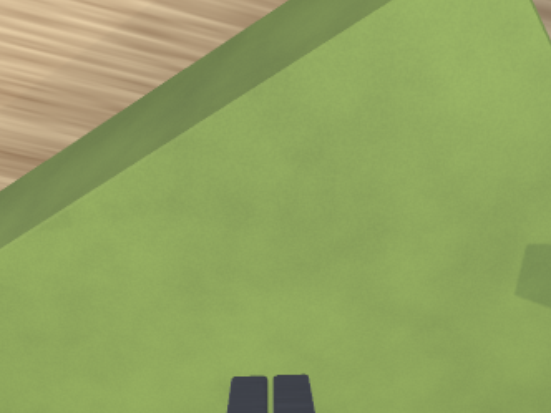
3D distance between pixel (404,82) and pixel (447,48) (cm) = 1.4
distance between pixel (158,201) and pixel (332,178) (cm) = 5.1
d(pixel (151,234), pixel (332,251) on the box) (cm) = 5.5
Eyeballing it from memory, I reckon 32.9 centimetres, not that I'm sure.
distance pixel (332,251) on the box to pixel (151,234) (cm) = 5.5
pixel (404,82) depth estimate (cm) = 18.2
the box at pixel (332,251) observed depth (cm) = 21
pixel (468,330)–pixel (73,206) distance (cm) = 13.3
